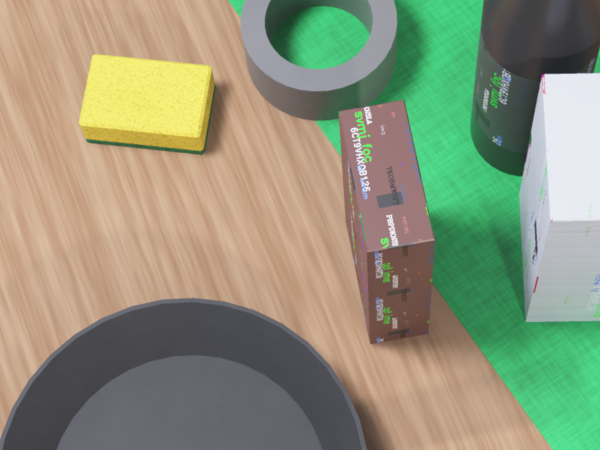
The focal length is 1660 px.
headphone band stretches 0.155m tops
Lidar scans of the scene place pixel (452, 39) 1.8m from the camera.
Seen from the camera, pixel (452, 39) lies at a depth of 1.8m.
